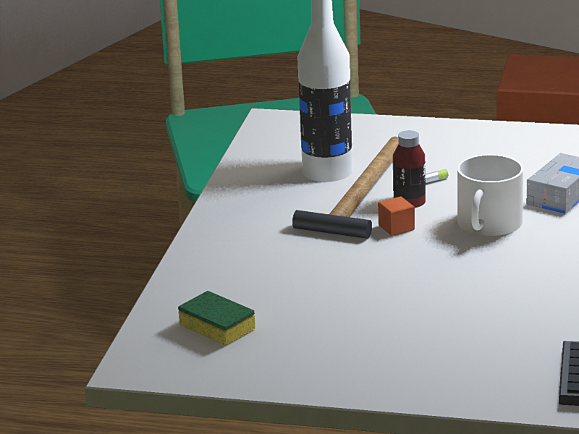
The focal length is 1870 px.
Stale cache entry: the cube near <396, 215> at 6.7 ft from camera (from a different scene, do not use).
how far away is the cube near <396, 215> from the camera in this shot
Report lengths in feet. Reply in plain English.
The z-distance from the camera to the cube near <396, 215> is 8.5 ft.
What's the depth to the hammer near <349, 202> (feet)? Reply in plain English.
Relative to the camera, the hammer near <349, 202> sits at a depth of 8.7 ft.
